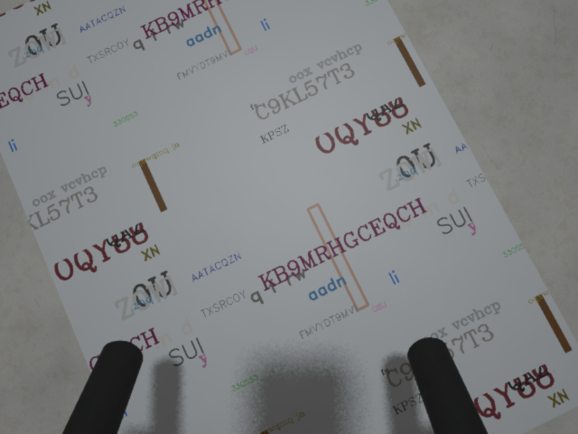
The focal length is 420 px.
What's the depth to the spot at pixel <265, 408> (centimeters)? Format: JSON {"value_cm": 19.5}
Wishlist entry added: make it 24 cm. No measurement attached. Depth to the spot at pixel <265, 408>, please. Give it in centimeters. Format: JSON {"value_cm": 19.5}
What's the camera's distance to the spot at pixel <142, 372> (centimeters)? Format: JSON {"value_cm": 19.9}
